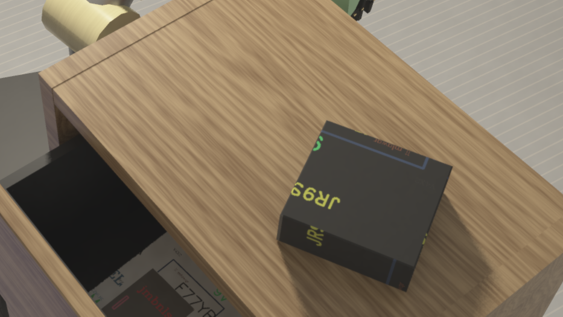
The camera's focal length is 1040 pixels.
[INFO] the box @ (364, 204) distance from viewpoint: 579 mm.
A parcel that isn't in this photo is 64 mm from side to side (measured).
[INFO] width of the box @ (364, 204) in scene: 77 mm.
